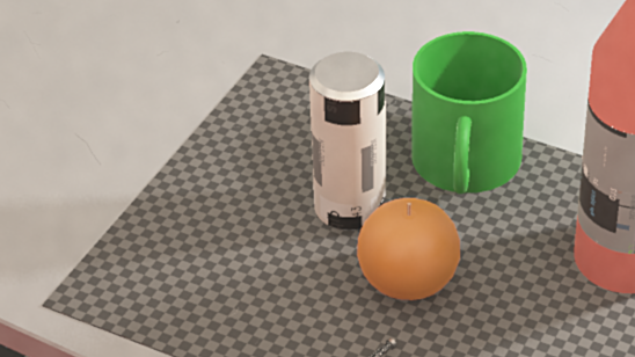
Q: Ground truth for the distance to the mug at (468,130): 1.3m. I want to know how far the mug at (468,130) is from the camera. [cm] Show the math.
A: Depth ≈ 130.0 cm (your figure)
So the depth is 130.0 cm.
